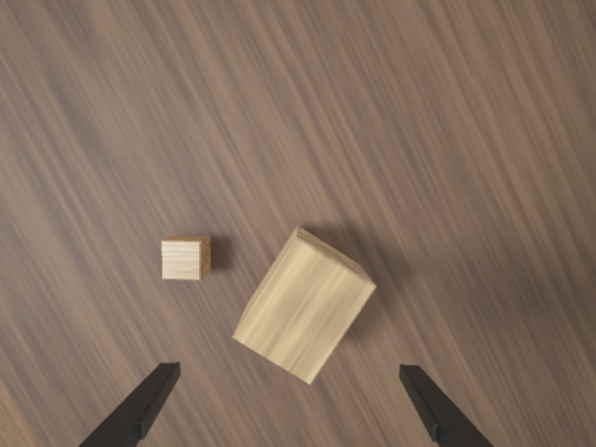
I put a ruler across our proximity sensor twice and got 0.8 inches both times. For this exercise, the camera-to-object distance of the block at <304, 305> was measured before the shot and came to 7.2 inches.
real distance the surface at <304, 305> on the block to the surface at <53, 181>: 7.4 inches.
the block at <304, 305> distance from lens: 7.2 inches.
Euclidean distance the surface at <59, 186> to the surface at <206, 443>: 8.1 inches.
